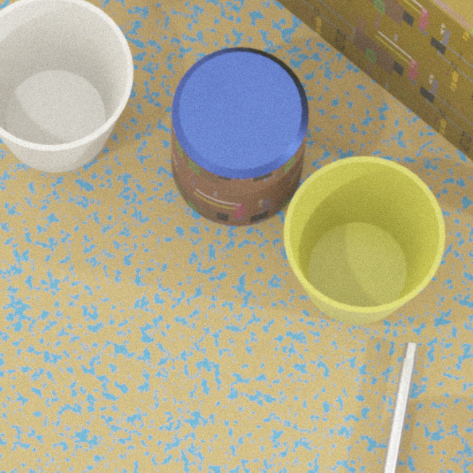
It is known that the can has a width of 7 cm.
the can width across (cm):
7
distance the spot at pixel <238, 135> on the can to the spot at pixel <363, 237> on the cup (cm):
13
